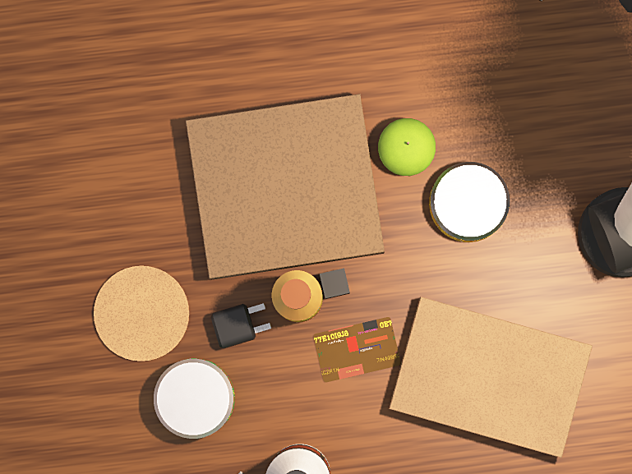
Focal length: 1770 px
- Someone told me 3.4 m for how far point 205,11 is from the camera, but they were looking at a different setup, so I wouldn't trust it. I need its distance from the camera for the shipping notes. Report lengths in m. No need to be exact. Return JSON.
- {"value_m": 1.9}
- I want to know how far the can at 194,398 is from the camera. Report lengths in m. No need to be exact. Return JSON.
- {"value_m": 1.9}
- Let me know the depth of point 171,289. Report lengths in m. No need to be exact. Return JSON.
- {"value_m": 1.9}
